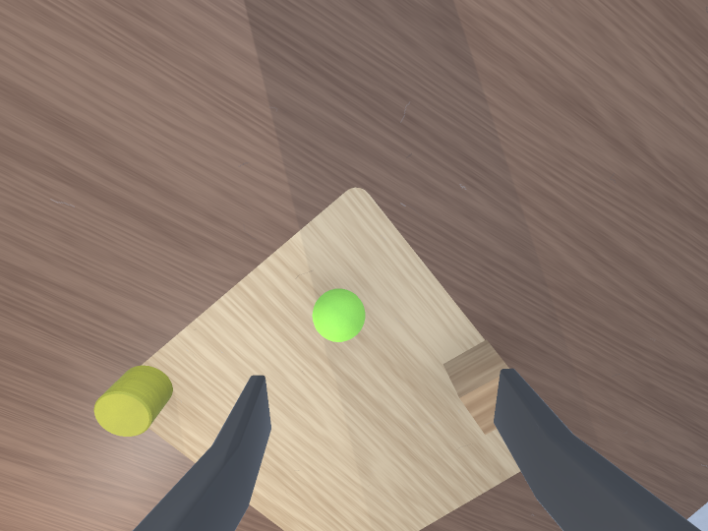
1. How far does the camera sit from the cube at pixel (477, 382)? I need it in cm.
24.8
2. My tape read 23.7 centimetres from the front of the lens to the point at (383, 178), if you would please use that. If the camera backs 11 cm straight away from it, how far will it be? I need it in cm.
34.7
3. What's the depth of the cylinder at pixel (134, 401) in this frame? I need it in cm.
24.7
